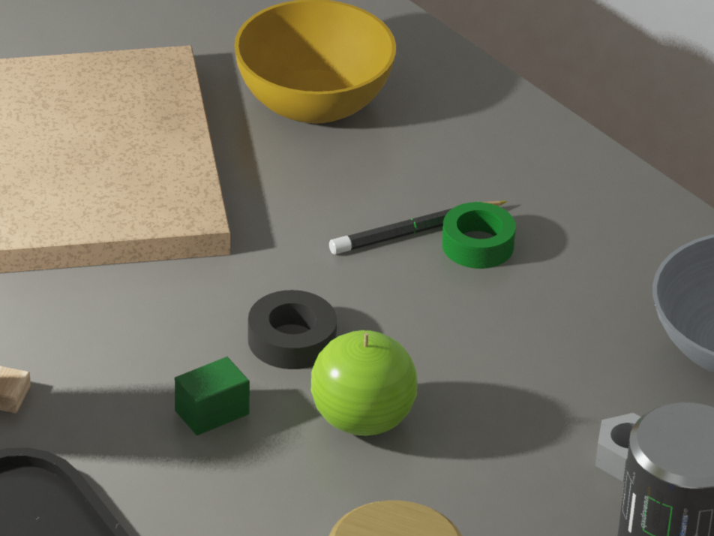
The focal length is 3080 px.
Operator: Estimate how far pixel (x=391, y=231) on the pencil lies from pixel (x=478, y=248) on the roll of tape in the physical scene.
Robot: 7 cm
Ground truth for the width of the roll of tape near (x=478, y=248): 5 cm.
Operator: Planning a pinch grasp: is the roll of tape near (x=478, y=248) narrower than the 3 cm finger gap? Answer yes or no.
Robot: no
